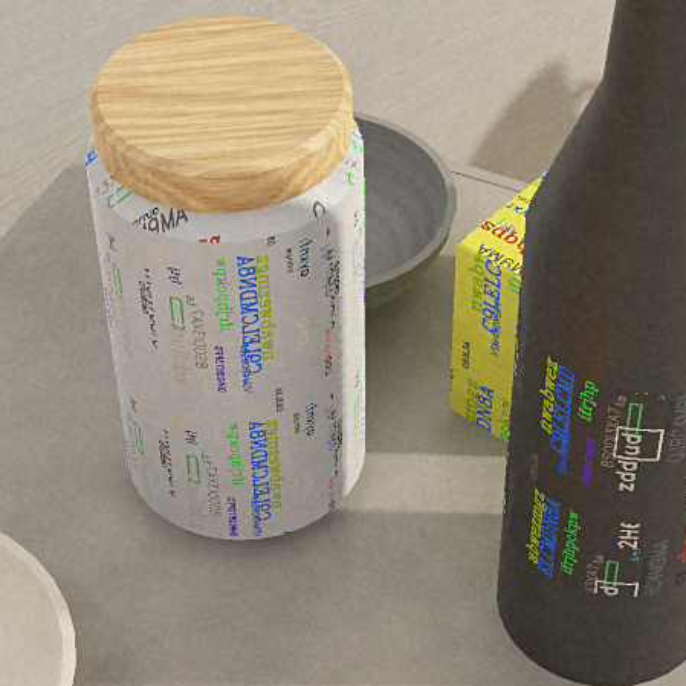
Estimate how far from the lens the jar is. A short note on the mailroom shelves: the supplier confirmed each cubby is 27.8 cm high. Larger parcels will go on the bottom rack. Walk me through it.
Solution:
Real size ~ 6.7 cm
Edges: (103, 279), (364, 276)
Size in pixels = sqrt((364 - 103)**2 + (279 - 276)**2) = 261 px
Focal length ~ 1870 px
Depth = focal length * real size / size in pixels = 1870 * 6.7 / 261 = 48.0 cm
